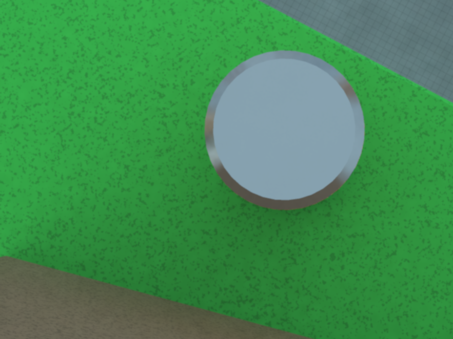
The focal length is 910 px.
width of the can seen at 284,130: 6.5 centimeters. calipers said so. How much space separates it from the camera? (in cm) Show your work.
True span: about 6.5 cm (your figure)
Edge pixels: (204, 130), (364, 130)
Apparent span = 364 - 204 = 160 px
Distance = focal length * true span / apparent span = 910 * 6.5 / 160 = 37.0 cm
